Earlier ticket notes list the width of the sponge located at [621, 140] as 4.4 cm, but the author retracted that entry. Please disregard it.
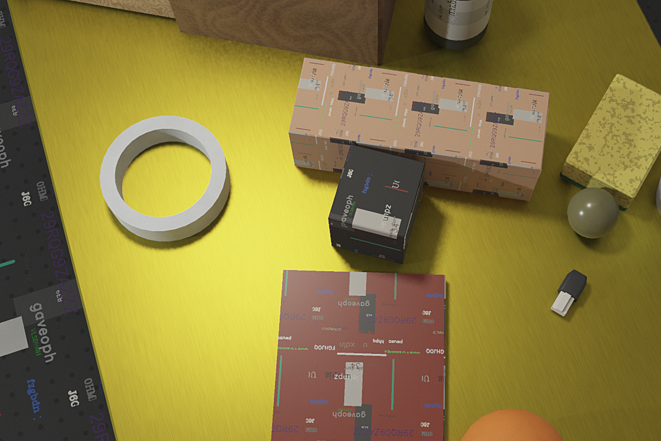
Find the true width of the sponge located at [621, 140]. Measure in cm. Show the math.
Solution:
Depth: about 76.9 cm
Opposite edges: (587, 123), (655, 160)
Size in pixels = sqrt((655 - 587)^2 + (160 - 123)^2) = 77 px
Focal length: about 970 px
Actual size = depth * size in pixels / focal length = 76.9 * 77 / 970 = 6.1 cm
